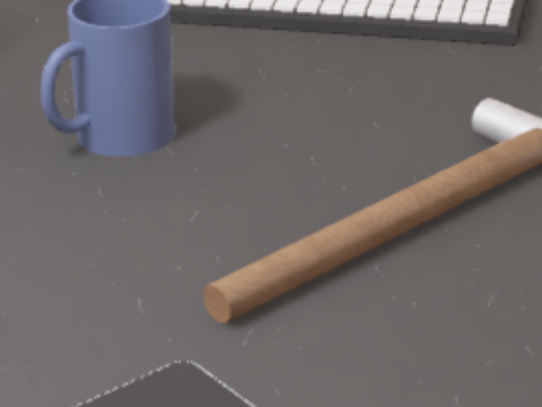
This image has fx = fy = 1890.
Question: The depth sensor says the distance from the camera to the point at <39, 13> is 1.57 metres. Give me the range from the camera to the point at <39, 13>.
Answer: 1.57 metres

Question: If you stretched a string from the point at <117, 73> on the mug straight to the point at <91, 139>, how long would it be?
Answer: 0.06 metres

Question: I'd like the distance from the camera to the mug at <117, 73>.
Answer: 1.31 metres

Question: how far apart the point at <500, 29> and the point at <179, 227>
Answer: 0.37 metres

